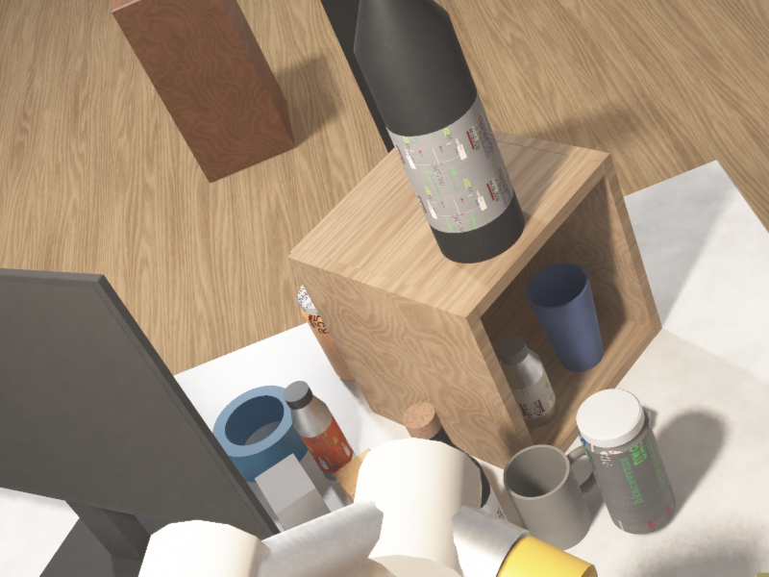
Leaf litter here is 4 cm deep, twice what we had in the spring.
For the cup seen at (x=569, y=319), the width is 6 cm.
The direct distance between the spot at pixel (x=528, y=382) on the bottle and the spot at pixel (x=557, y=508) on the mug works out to 15.3 cm.
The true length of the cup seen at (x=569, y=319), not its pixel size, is 12.1 cm.
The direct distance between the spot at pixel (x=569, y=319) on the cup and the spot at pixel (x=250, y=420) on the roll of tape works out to 42.4 cm.
